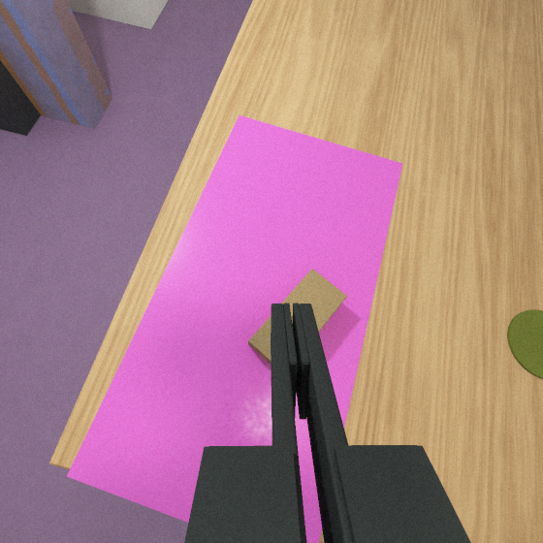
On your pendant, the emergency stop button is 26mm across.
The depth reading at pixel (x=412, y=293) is 438mm.
